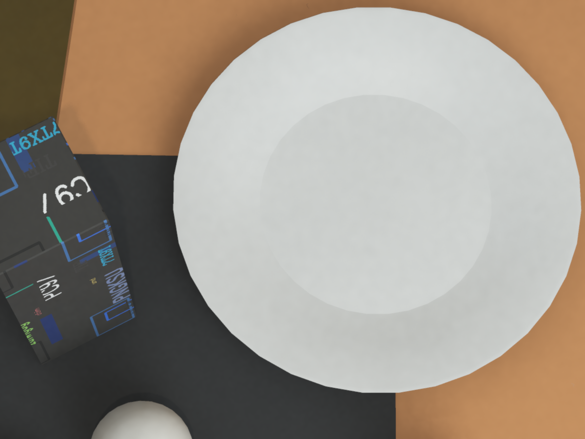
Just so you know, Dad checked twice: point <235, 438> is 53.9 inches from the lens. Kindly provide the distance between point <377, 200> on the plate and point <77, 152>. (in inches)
approx. 9.8 inches

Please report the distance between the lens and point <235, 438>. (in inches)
53.9 inches

